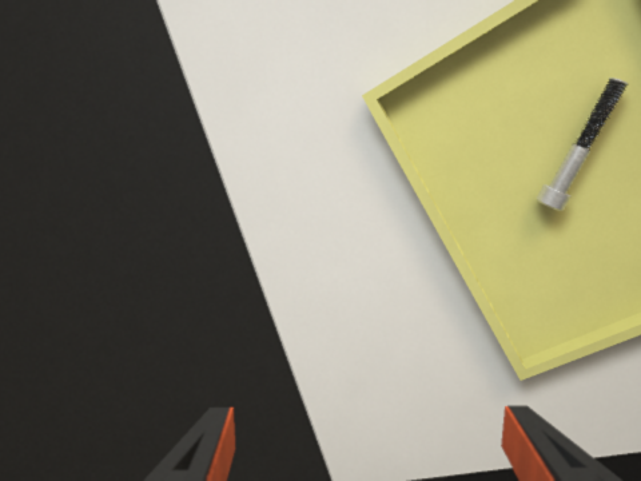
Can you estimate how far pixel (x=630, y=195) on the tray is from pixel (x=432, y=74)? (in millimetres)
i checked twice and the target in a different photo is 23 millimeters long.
102
